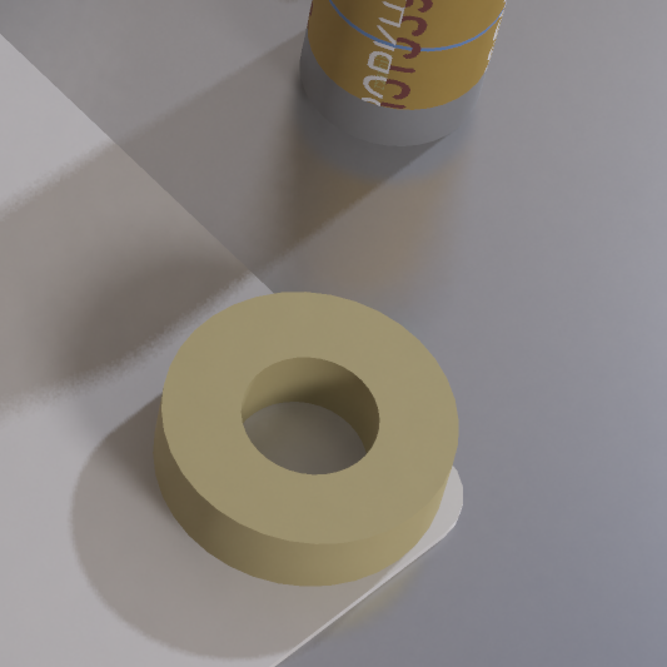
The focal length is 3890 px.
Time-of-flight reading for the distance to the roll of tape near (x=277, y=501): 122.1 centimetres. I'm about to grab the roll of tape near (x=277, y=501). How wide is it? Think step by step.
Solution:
Depth = 122.1 cm (your figure)
Edge pixels: (162, 400), (447, 478)
Size in pixels = sqrt((447 - 162)^2 + (478 - 400)^2) = 295 px
Physical size = depth * size in pixels / focal length = 122.1 * 295 / 3890 = 9.3 cm
